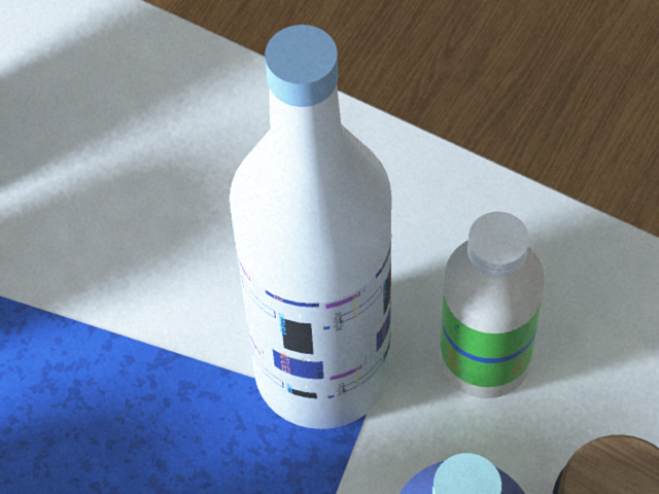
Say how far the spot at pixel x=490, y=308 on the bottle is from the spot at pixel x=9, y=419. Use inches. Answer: 11 inches.
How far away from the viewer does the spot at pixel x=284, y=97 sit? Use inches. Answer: 29.9 inches.
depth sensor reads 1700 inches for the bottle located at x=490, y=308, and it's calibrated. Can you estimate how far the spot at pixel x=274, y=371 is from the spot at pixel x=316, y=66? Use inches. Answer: 9.7 inches.
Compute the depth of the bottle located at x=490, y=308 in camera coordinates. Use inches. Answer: Roughly 36.2 inches. The 1700 inches figure must have the wrong number or unit.
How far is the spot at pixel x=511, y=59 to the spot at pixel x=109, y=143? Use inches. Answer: 40.9 inches.
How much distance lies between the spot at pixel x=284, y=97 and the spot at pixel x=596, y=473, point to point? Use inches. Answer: 10 inches.
